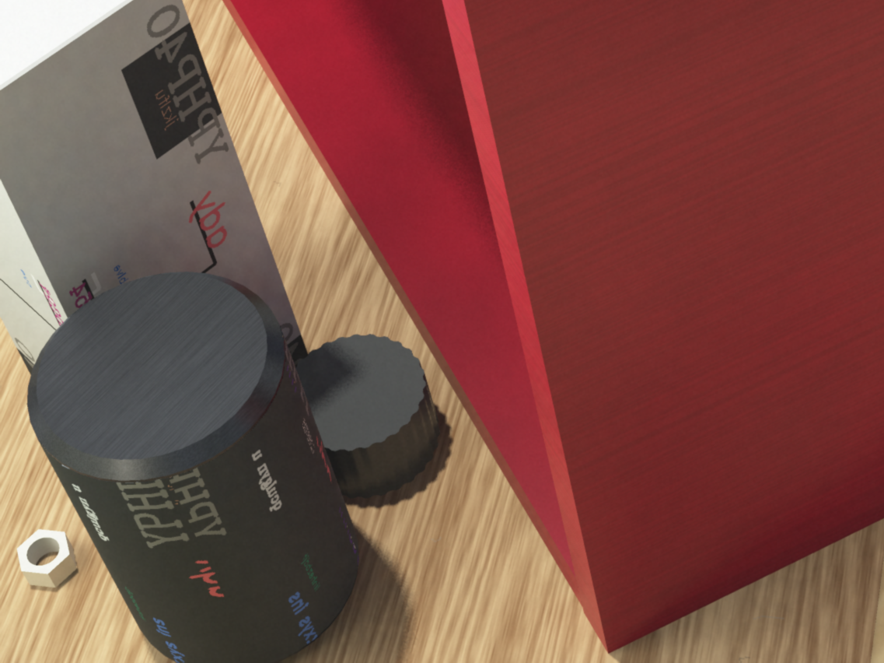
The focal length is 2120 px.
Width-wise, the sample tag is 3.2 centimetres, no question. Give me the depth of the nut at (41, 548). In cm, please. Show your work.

Real size ≈ 1.7 cm
Edges: (20, 563), (73, 553)
Apparent size = √((73 - 20)² + (563 - 553)²) = 54 px
Depth = focal length · real size / apparent size = 2120 · 1.7 / 54 = 66.7 cm
